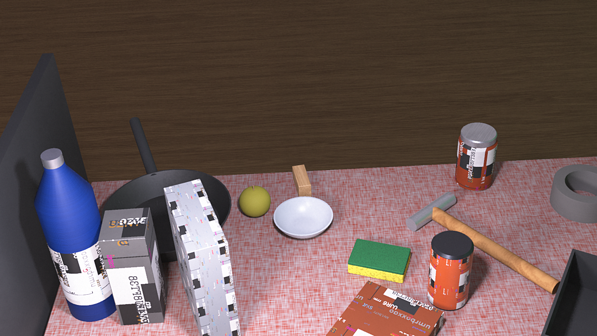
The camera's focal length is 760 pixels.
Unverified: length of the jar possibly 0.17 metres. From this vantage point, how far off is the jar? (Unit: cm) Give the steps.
Actual span ≈ 13.1 cm
Opposite edges: (472, 190), (480, 122)
Span in pixels = √((480 − 472)² + (190 − 122)²) = 68 px
Distance from the camera = focal length × actual span ÷ span in pixels = 760 × 13.1 ÷ 68 = 146.4 cm
